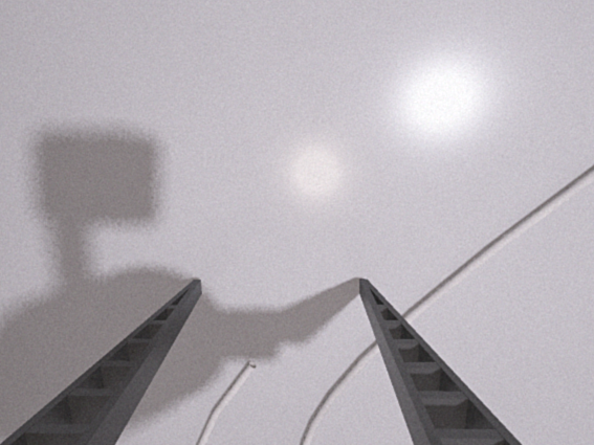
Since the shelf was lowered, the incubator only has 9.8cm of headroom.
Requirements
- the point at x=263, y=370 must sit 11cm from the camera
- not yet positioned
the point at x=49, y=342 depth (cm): 17.9
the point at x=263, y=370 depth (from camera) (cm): 18
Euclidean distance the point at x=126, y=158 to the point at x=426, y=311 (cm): 15.7
